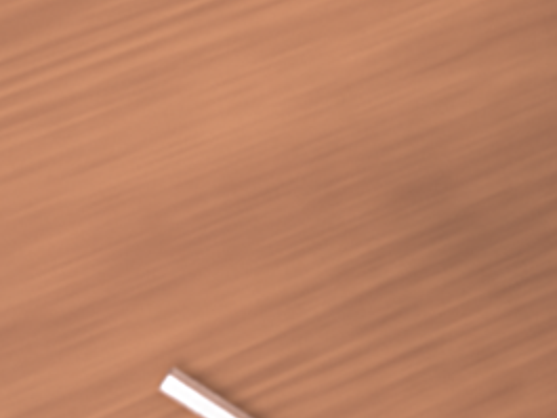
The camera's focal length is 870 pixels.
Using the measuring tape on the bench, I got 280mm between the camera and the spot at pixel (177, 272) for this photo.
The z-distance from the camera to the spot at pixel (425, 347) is 294mm.
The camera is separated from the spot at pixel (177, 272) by 280mm.
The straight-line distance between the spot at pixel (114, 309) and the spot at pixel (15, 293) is 30mm.
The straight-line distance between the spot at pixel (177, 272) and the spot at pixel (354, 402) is 74mm.
